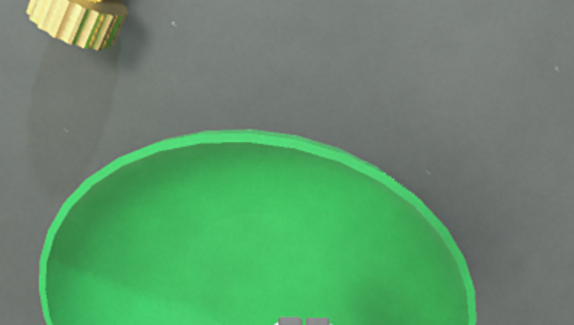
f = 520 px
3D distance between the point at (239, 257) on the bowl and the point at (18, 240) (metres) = 0.122
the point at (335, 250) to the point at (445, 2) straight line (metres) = 0.119
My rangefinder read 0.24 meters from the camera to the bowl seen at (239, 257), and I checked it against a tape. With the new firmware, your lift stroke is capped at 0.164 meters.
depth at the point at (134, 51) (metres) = 0.209
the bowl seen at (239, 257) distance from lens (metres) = 0.24
